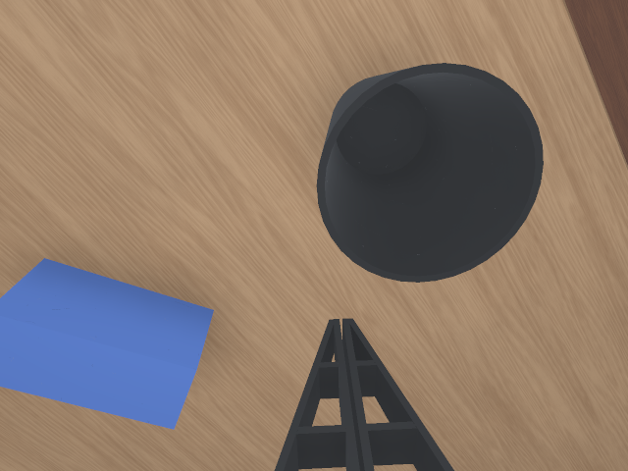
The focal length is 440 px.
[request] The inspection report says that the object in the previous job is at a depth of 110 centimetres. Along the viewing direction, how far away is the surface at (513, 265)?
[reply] 30.6 centimetres
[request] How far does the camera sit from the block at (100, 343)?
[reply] 24.5 centimetres
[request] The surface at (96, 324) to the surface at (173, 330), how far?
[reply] 4.4 centimetres
